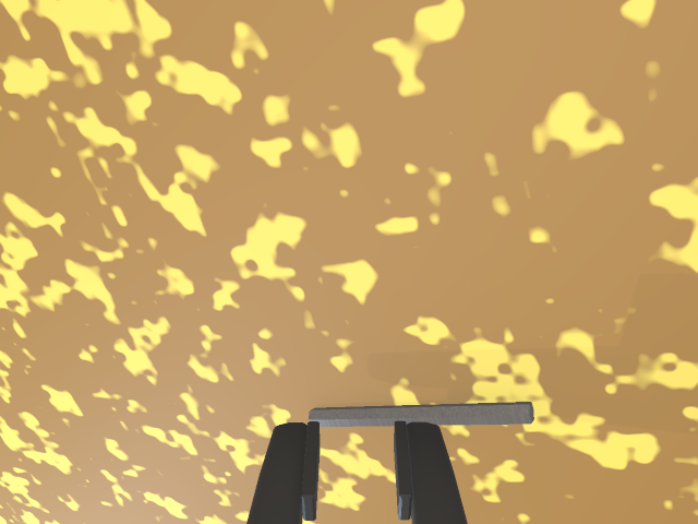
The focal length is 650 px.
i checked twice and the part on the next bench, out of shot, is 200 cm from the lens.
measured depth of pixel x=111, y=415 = 19 cm
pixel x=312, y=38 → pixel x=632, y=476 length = 11 cm
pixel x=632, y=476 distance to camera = 14 cm
